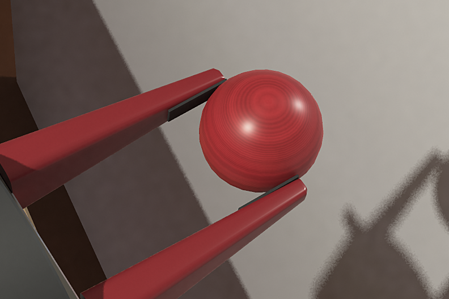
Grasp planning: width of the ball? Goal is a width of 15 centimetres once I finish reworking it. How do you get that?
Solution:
Distance from the camera ≈ 34.9 cm
Opposite edges: (203, 153), (318, 106)
Apparent span = √((318 - 203)² + (153 - 106)²) = 124 px
Focal length ≈ 1100 px
True span = distance from the camera · apparent span / focal length = 34.9 · 124 / 1100 = 3.9 cm
